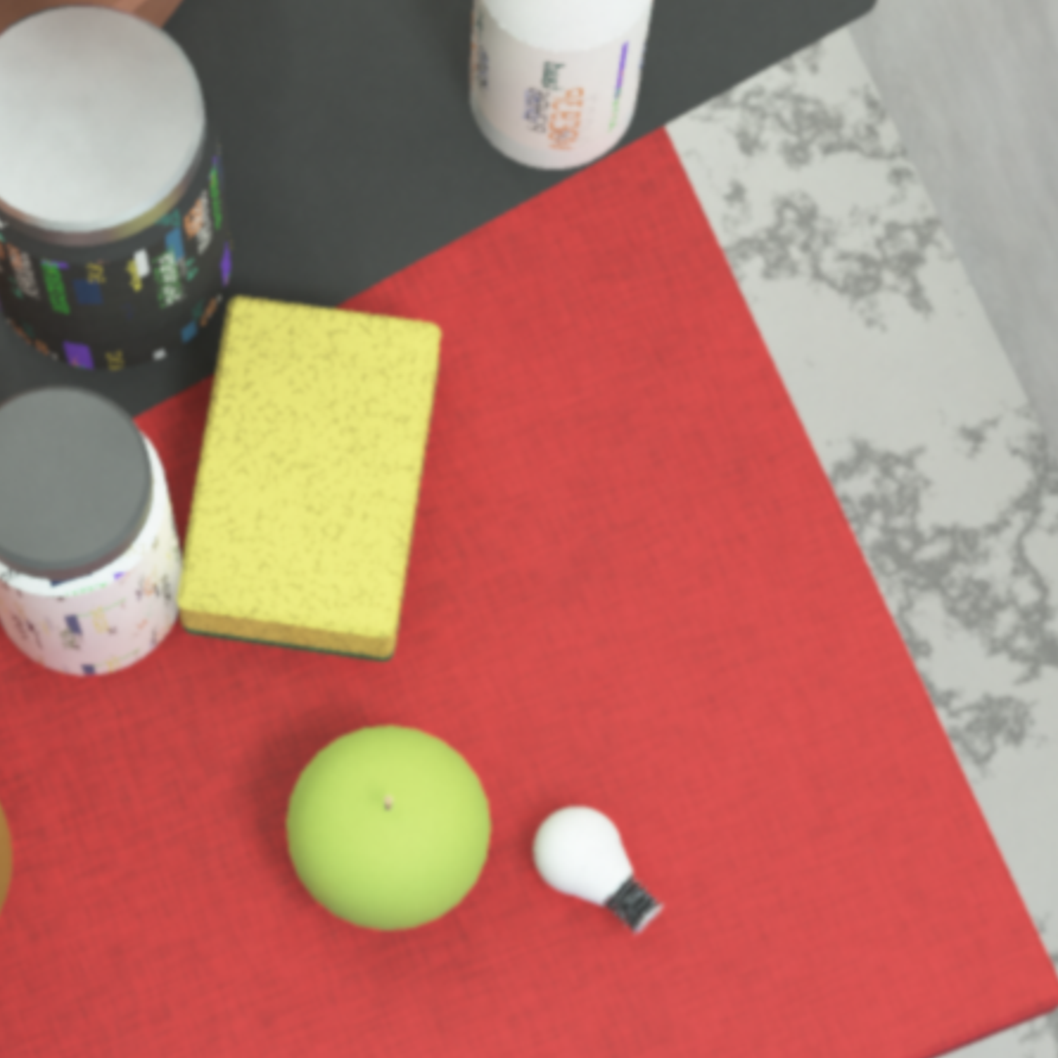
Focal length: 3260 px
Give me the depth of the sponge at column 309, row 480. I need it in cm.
100.9cm

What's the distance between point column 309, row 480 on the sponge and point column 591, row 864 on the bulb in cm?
14.7cm

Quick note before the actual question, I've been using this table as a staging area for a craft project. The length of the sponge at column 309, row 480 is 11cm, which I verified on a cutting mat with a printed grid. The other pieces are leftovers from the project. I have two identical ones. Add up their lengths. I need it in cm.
22cm

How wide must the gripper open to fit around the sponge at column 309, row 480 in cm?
6.9cm

